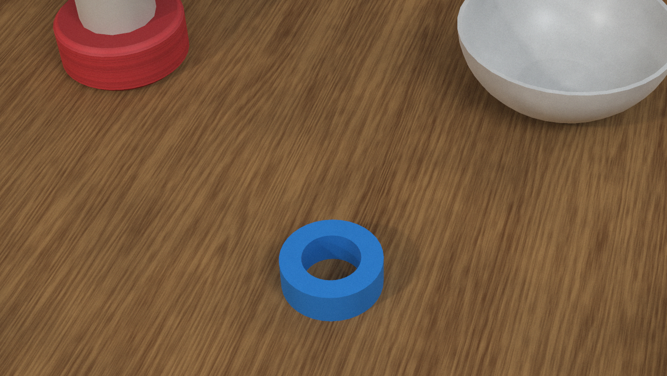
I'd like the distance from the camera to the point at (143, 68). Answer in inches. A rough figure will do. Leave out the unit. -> 27
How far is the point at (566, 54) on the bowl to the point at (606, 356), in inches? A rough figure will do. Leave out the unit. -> 10
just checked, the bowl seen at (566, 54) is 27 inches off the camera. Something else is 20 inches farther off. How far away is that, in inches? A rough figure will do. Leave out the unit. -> 47
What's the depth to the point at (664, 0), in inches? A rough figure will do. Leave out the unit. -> 74
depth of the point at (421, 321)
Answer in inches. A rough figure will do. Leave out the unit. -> 21
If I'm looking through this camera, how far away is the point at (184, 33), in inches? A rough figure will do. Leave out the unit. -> 27
